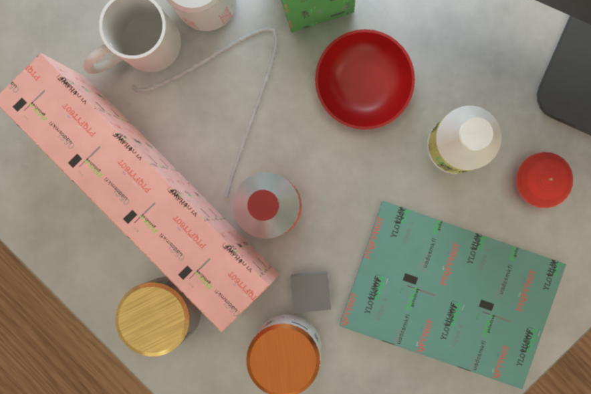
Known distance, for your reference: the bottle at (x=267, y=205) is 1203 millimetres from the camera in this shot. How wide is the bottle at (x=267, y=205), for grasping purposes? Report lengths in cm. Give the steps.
Distance = 120.3 cm, as given
Opposite edges: (236, 190), (297, 221)
Size in the image = sqrt((297 - 236)^2 + (221 - 190)^2) = 68 px
Focal length: about 1130 px
Physical size = distance * size in the image / focal length = 120.3 * 68 / 1130 = 7.2 cm
